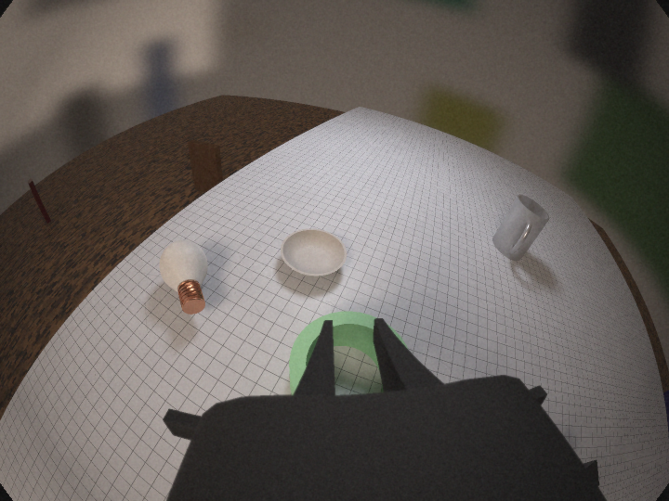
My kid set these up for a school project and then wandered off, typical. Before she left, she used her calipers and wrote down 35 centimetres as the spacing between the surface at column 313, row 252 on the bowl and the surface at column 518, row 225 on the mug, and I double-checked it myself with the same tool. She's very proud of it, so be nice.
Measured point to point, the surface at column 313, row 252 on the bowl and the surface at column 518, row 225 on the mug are 35 centimetres apart.
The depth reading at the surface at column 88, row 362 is 16.5 centimetres.
